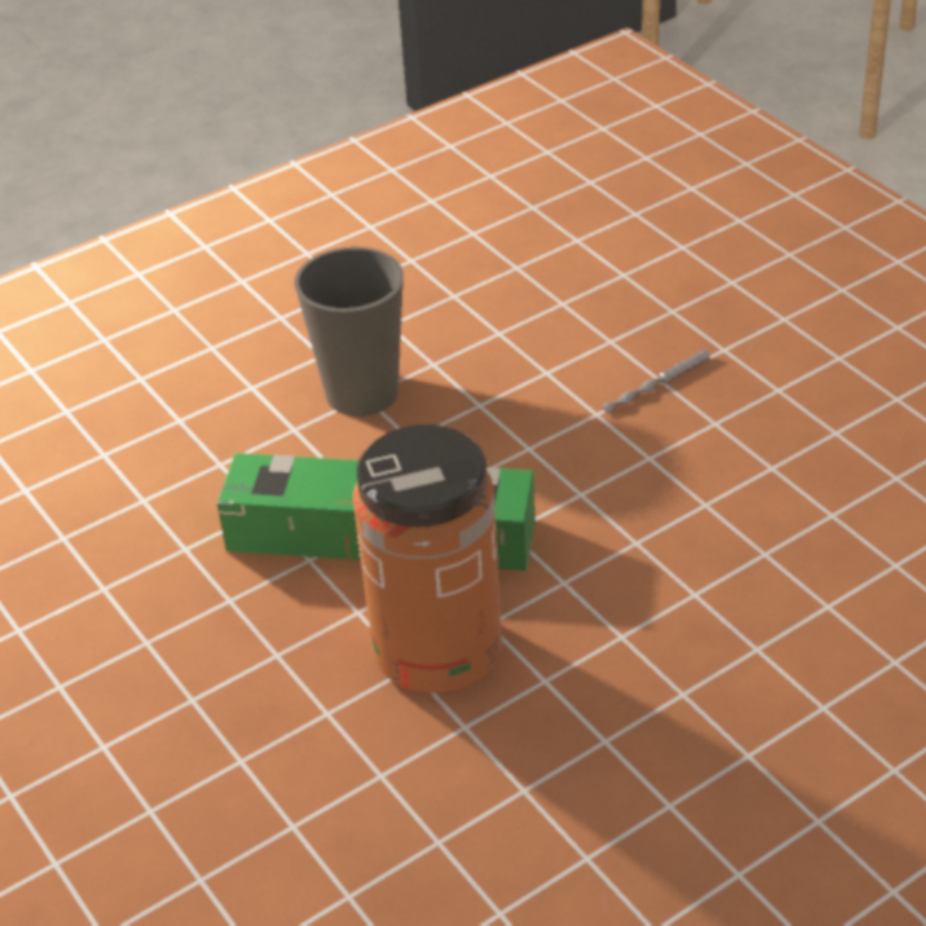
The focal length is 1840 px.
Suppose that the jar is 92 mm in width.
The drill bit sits 1581 mm from the camera.
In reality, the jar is 92 mm wide.
